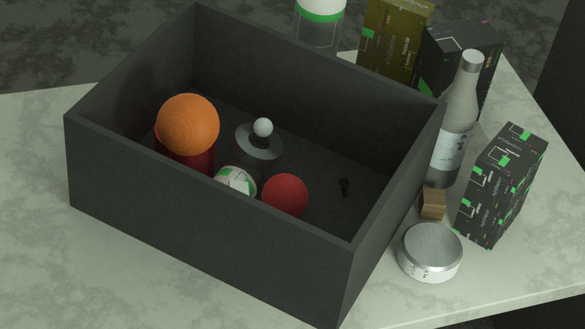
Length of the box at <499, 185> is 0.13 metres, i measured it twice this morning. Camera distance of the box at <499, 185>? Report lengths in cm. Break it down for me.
Actual span ≈ 13.0 cm, as given
Opposite edges: (474, 242), (522, 128)
Span in pixels = √((522 − 474)² + (242 − 128)²) = 124 px
Focal length ≈ 970 px
Distance = focal length × actual span ÷ span in pixels = 970 × 13.0 ÷ 124 = 101.7 cm
